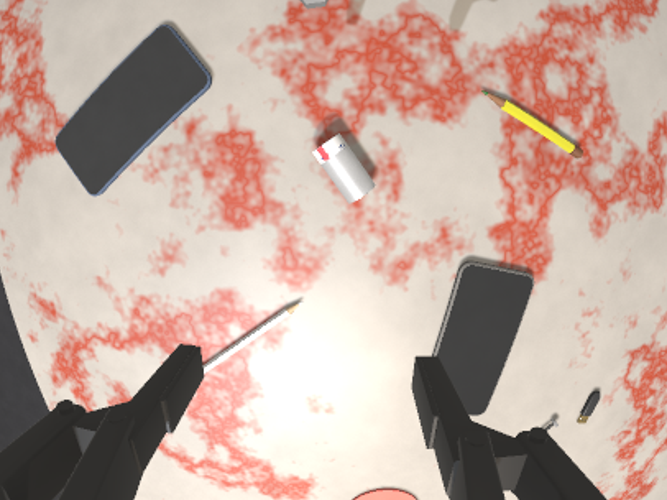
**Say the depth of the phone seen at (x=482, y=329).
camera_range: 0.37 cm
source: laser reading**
That 0.37 cm doesn't fit this picture. I'd estimate 36.5 cm.

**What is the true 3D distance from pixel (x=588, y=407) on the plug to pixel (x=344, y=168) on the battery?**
I'd say 38.2 cm.

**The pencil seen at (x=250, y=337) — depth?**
Maybe 36.9 cm.

